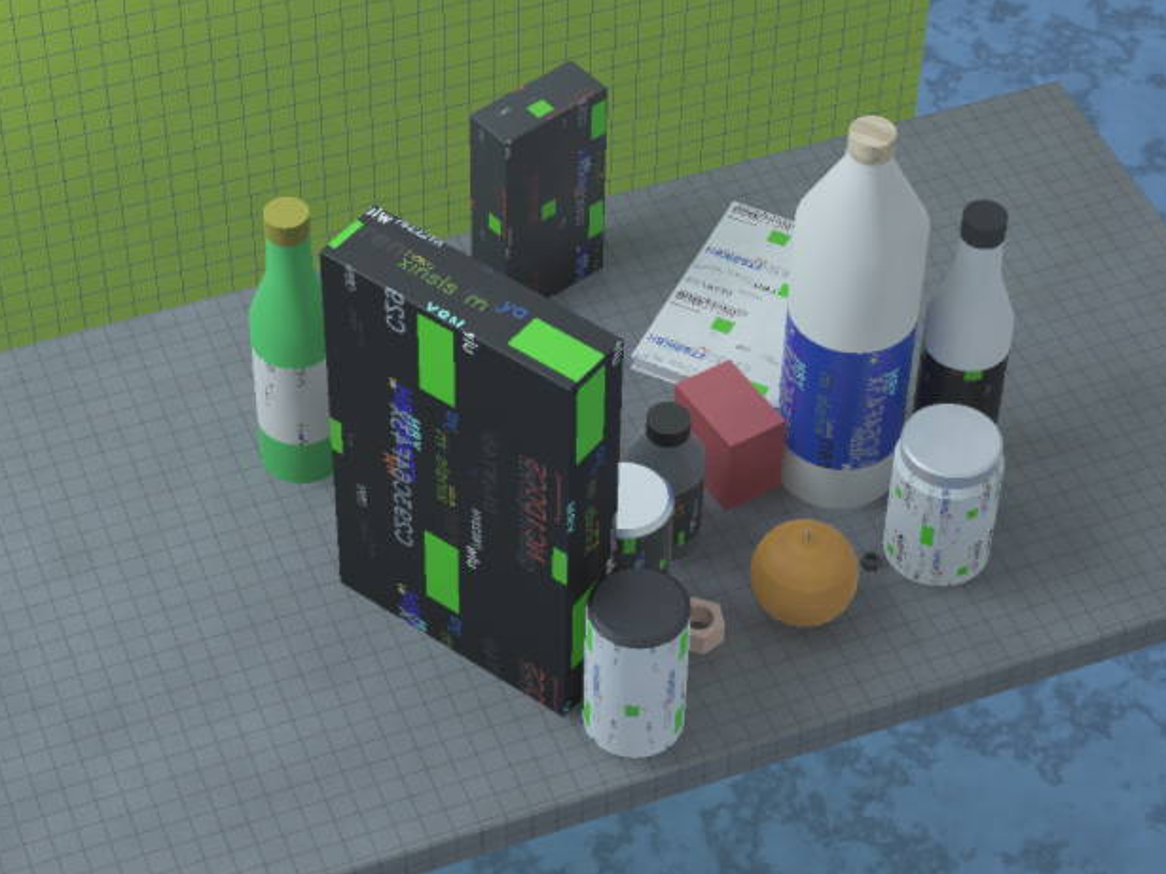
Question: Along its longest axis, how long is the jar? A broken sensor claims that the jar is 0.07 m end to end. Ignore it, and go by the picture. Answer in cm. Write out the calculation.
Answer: Distance from the camera ≈ 209.7 cm
Endpoints: (931, 585), (957, 405)
Span in pixels = √((957 - 931)² + (585 - 405)²) = 182 px
Focal length ≈ 3120 px
Actual span = distance from the camera · span in pixels / focal length = 209.7 · 182 / 3120 = 12.2 cm
